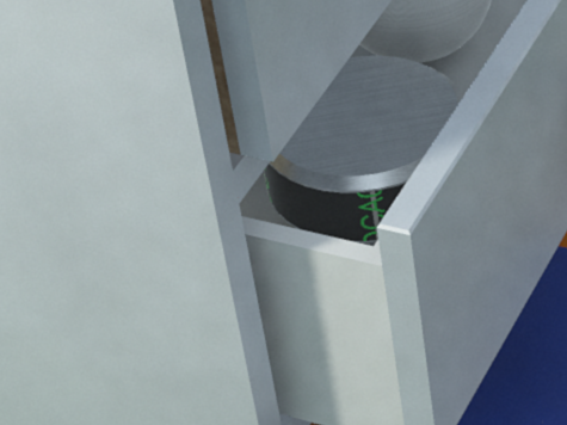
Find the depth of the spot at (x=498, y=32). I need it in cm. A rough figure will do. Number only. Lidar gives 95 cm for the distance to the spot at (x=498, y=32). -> 95
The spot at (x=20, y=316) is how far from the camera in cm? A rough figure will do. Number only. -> 79
